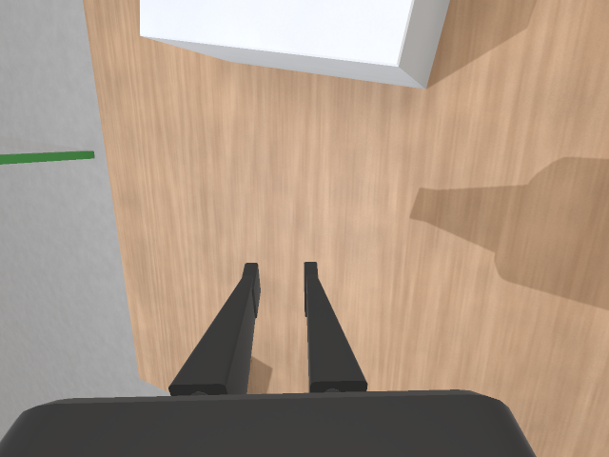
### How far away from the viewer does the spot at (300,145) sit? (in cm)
Roughly 25.1cm.

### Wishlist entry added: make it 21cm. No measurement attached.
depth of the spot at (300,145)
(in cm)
Roughly 25.1cm.

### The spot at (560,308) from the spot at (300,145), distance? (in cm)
Roughly 19.7cm.

